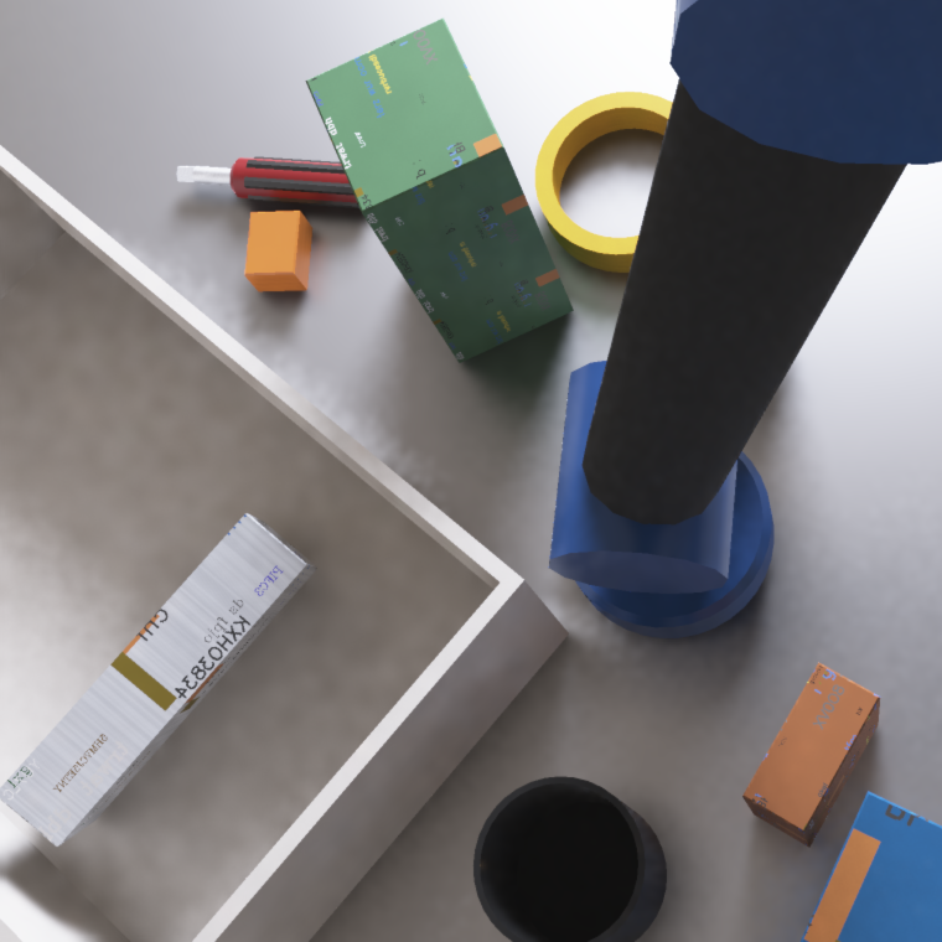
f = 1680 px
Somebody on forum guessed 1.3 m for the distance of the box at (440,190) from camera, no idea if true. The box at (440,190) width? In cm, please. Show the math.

Distance from the camera ~ 73.2 cm
Edge pixels: (371, 227), (509, 163)
Span in pixels = sqrt((509 - 371)**2 + (227 - 163)**2) = 152 px
Physical span = distance from the camera * span in pixels / focal length = 73.2 * 152 / 1680 = 6.6 cm
